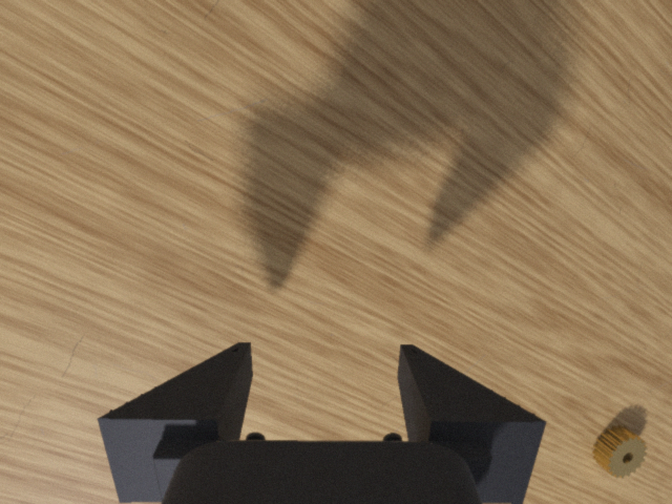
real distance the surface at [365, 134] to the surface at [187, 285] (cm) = 9.5
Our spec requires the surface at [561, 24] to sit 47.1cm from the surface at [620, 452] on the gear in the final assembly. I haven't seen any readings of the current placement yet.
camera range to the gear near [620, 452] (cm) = 22.9
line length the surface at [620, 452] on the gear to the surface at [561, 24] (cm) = 22.9
